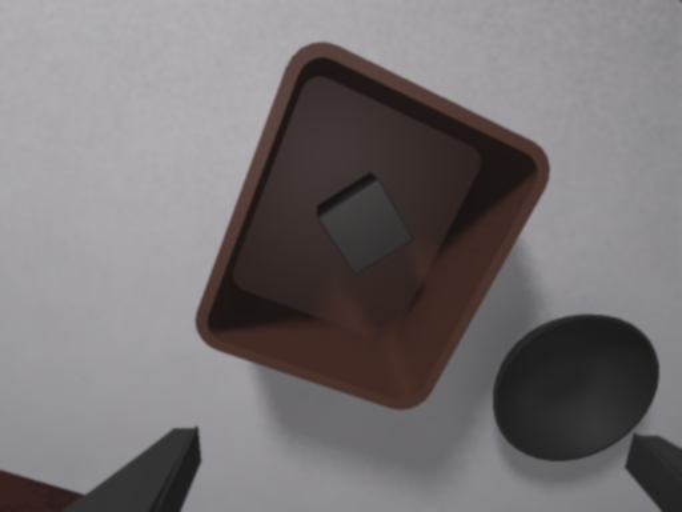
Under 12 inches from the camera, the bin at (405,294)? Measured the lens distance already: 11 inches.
Yes.
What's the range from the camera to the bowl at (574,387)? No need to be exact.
Approx. 12 inches.
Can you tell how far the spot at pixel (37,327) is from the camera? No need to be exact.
Approx. 11 inches.
